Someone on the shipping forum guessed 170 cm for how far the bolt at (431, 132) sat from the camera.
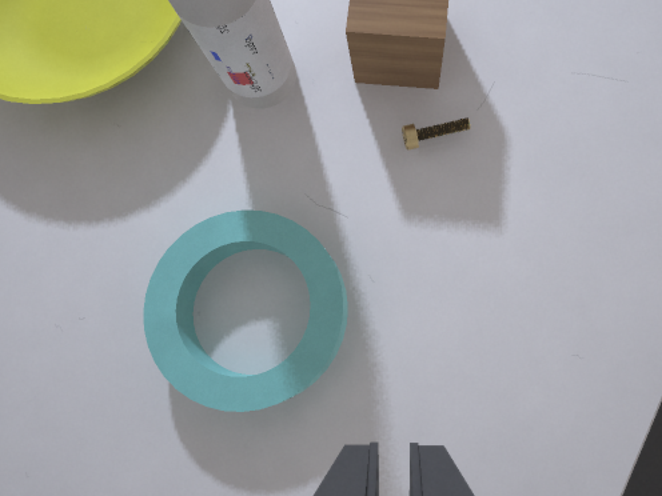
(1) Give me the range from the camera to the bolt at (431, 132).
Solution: The depth is 31.2 cm.
